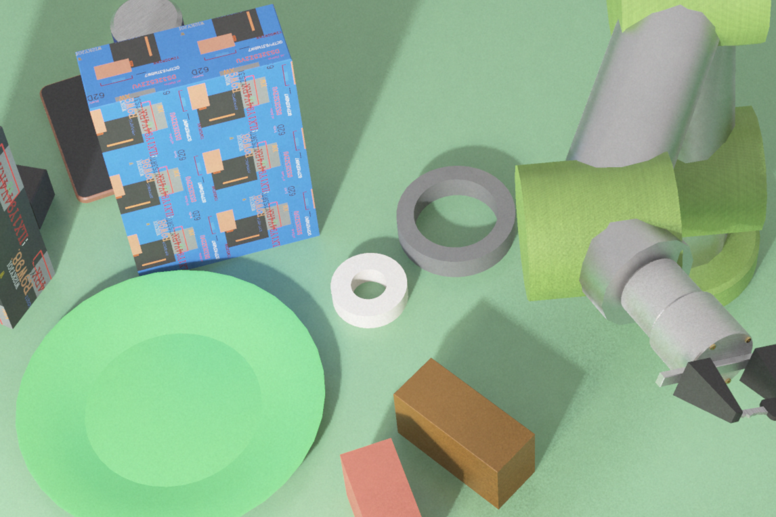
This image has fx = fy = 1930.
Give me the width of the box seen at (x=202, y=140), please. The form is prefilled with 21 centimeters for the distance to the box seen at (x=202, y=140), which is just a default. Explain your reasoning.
Depth ≈ 160.9 cm
Endpoints: (107, 167), (301, 119)
Span in the image = √((301 - 107)² + (167 - 119)²) = 200 px
Real span = depth · span in the image / focal length = 160.9 · 200 / 1930 = 16.7 cm
